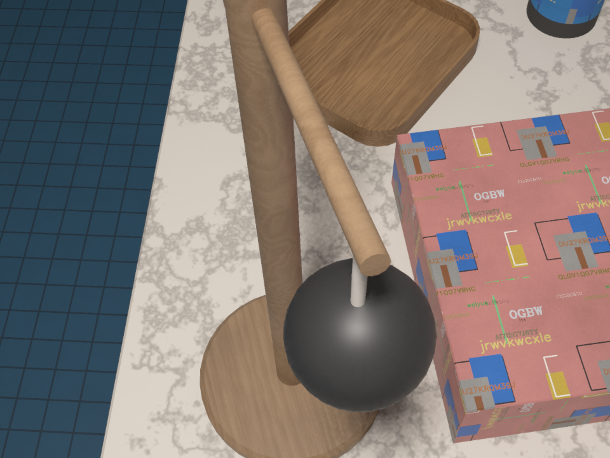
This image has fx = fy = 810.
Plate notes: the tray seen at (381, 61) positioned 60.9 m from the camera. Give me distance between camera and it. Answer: Roughly 60.9 cm. The 60.9 m figure must have the wrong number or unit.
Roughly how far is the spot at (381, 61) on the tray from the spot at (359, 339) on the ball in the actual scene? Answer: 44.5 cm
